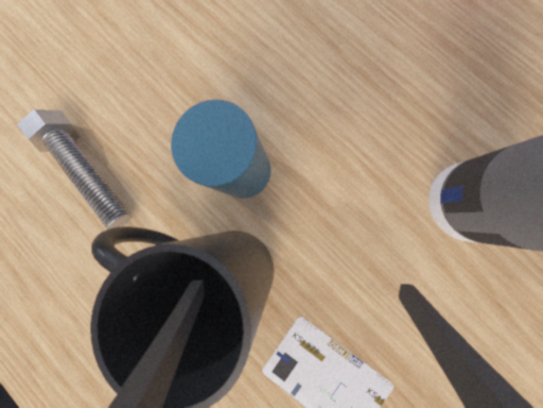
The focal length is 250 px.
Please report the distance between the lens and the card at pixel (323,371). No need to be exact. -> around 19 centimeters
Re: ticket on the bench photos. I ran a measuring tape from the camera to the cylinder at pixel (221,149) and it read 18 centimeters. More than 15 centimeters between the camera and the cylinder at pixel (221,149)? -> yes
